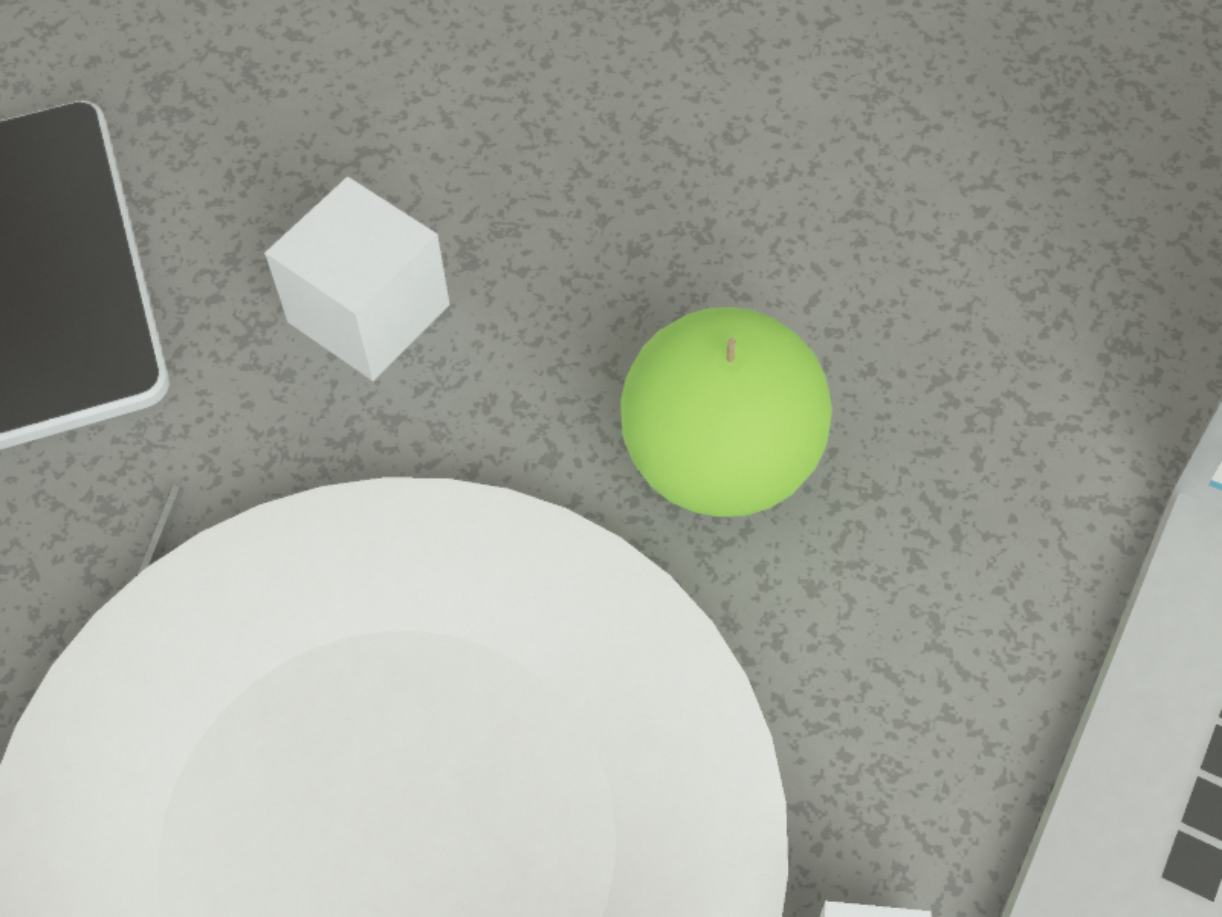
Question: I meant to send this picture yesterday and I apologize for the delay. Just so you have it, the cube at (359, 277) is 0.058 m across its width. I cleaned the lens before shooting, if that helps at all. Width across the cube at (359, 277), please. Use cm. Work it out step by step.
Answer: True size ≈ 5.8 cm (as stated)
So the width is 5.8 cm.
